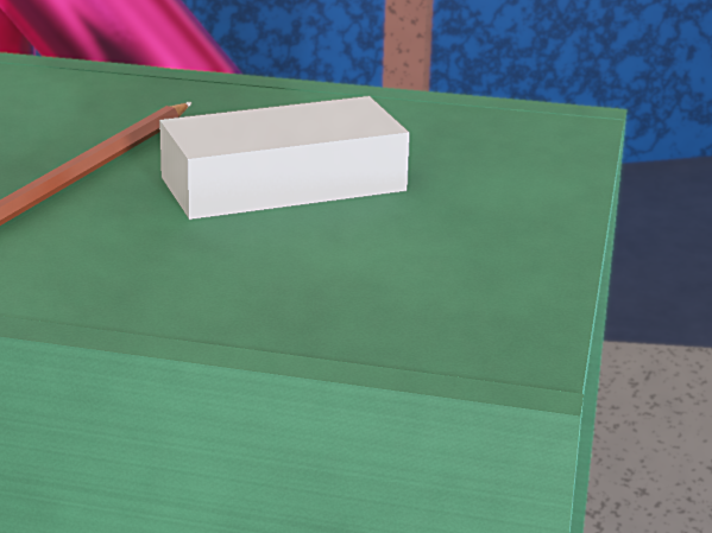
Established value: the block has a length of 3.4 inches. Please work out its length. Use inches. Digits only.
3.4
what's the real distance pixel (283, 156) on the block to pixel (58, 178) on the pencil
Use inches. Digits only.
3.1
